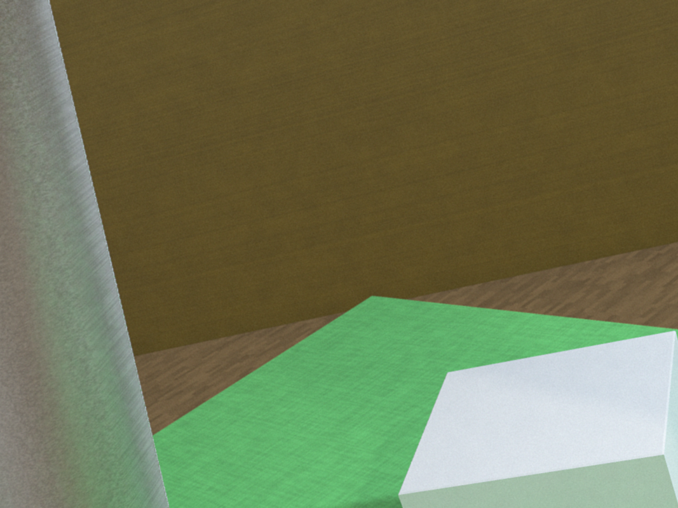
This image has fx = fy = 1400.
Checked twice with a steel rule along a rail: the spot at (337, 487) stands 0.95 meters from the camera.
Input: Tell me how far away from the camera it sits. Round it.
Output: 0.95 meters
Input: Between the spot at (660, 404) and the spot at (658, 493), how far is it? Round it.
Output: 0.05 meters
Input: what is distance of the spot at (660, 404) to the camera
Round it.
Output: 0.71 meters
